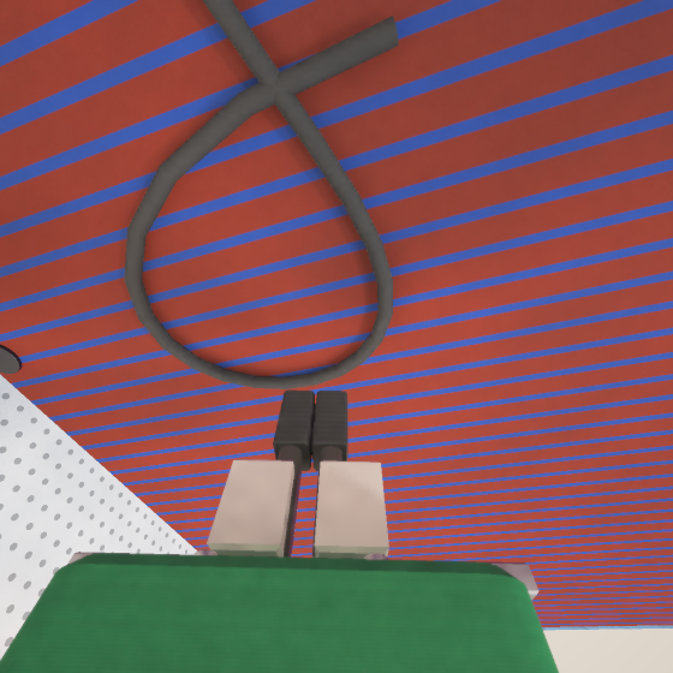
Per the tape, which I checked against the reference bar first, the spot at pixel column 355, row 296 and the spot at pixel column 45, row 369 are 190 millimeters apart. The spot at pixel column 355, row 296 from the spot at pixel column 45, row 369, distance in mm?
190 millimeters.
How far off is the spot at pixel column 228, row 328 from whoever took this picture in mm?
168 millimeters.
